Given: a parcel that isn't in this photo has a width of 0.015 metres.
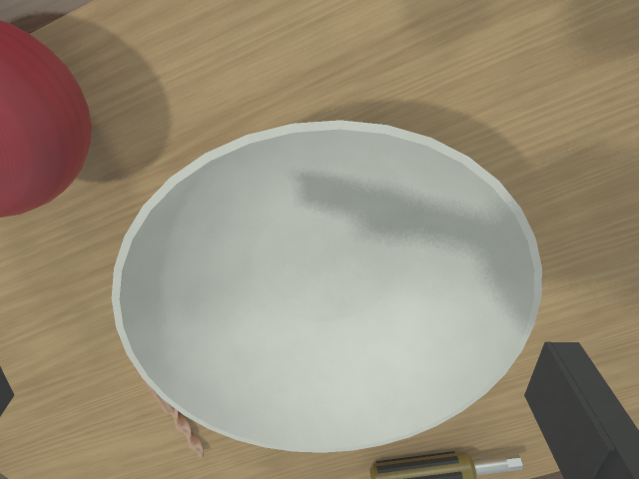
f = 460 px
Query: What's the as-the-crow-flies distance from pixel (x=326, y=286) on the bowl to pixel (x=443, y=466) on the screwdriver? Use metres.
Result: about 0.166 metres
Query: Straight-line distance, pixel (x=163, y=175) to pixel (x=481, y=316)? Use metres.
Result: about 0.162 metres
